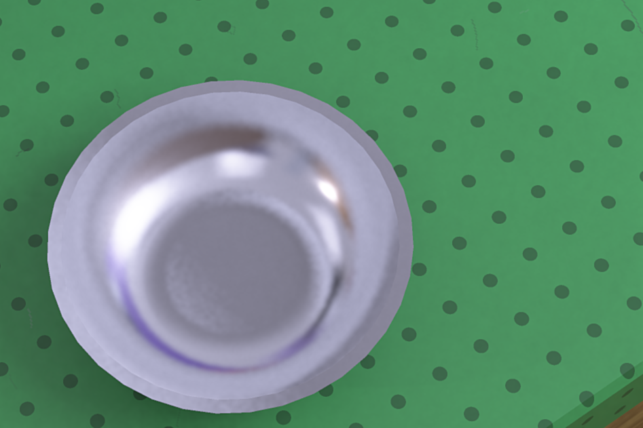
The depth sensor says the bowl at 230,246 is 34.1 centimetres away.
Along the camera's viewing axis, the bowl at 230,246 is 34.1 centimetres out.
